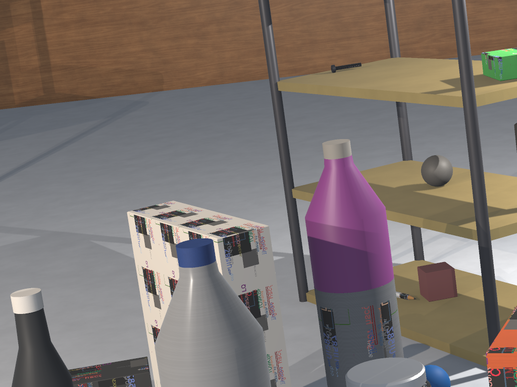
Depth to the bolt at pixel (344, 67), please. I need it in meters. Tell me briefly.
It's roughly 1.91m from the lens.
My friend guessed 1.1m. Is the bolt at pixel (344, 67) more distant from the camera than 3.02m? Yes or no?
No.
